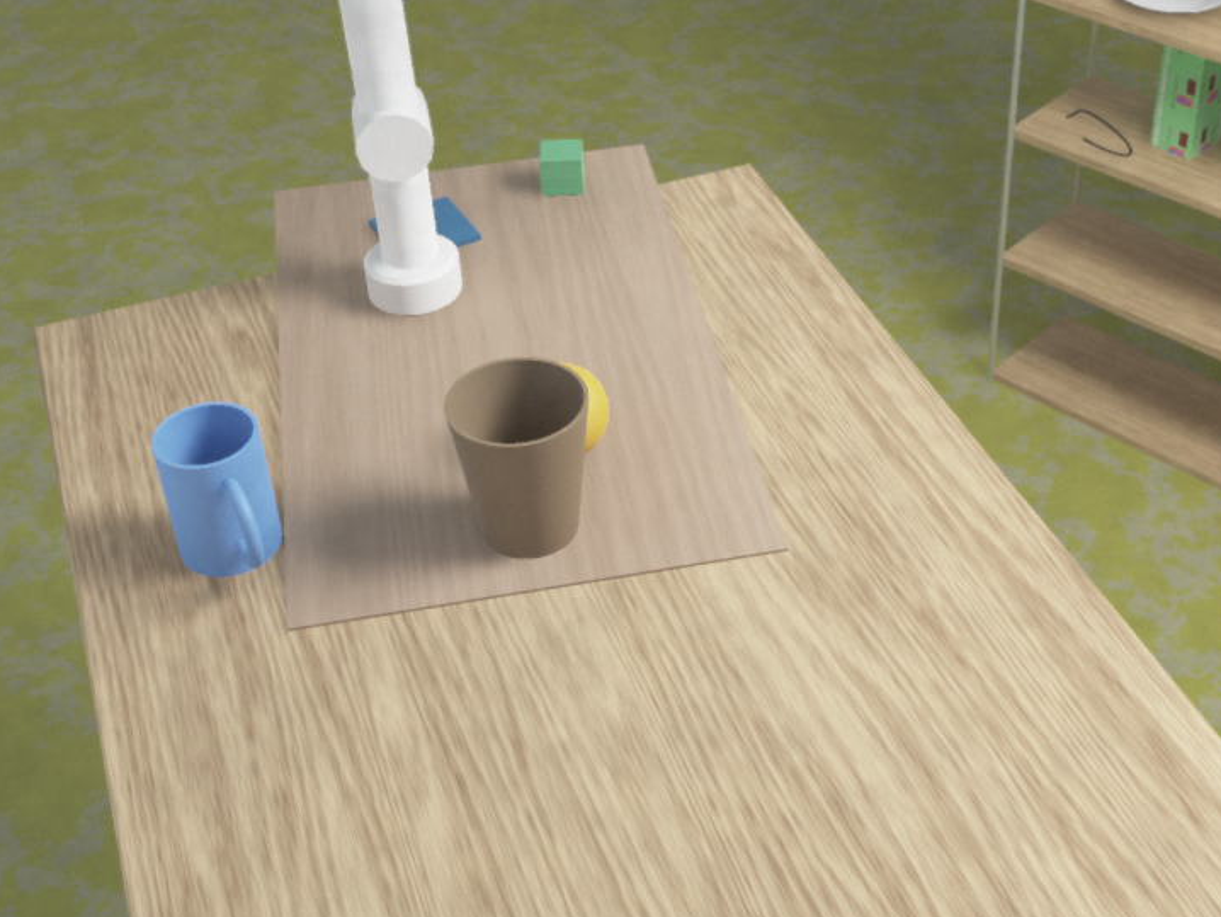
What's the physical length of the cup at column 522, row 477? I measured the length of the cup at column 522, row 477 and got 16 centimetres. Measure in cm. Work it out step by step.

True size = 16.0 cm, as given
No estimate is needed, so the answer is 16.0 cm.
